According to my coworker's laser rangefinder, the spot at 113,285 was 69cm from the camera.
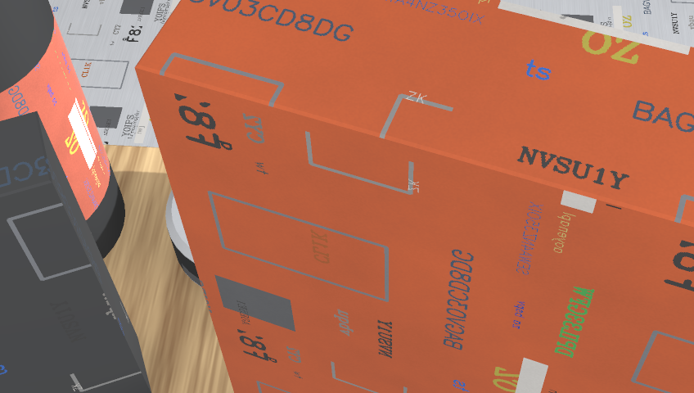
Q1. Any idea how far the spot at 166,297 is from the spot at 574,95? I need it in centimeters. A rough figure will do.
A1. 48cm.

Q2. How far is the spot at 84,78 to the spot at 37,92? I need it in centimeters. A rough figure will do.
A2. 166cm.

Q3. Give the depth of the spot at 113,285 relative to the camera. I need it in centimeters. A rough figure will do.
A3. 69cm.

